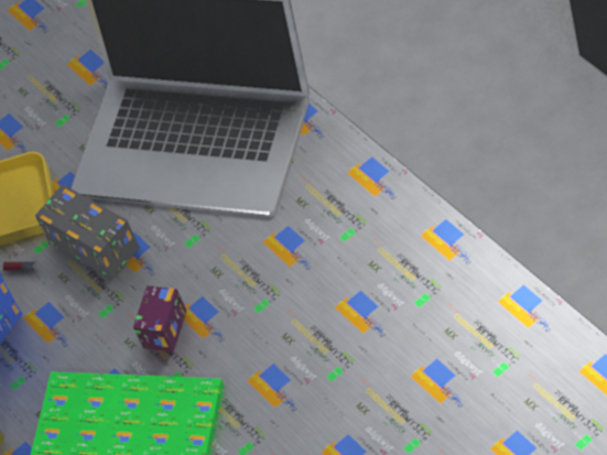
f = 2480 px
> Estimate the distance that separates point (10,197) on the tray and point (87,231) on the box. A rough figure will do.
Approx. 21 centimeters
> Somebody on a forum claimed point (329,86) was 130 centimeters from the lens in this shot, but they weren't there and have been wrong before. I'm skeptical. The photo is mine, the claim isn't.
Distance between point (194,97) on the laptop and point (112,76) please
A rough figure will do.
Approx. 14 centimeters
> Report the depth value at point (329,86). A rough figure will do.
Approx. 481 centimeters
